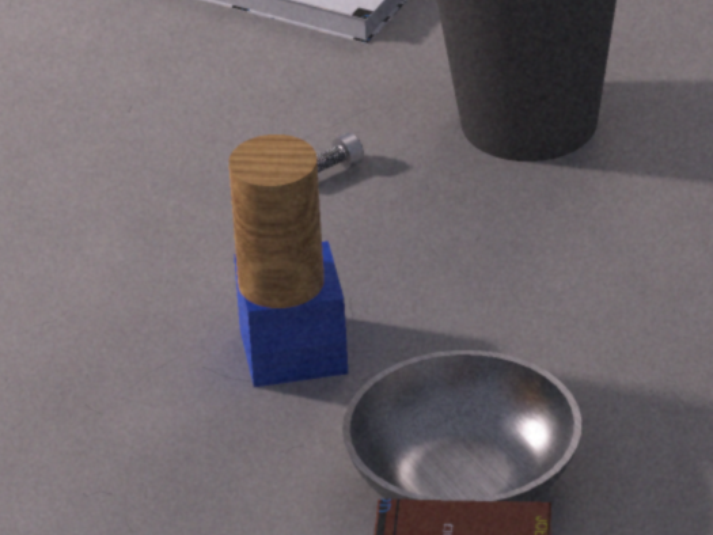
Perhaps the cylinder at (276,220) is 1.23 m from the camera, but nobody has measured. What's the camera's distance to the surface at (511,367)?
About 1.57 m.
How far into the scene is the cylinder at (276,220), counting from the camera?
About 1.55 m.
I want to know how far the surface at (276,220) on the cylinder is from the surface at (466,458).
About 0.13 m.
